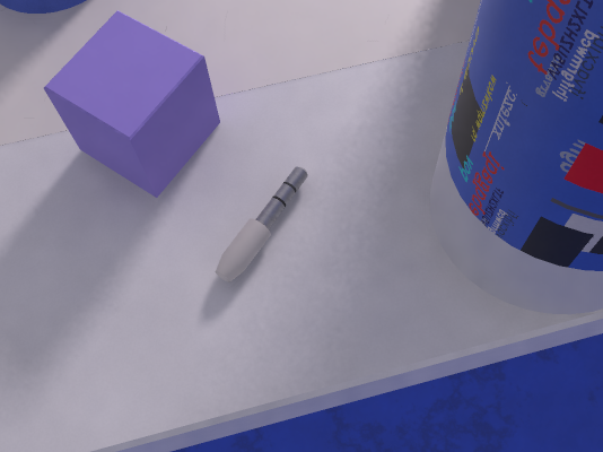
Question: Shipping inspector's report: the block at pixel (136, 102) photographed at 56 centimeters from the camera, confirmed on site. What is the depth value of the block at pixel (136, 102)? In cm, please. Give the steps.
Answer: Depth ≈ 56.0 cm (given)
So the depth is 56.0 cm.
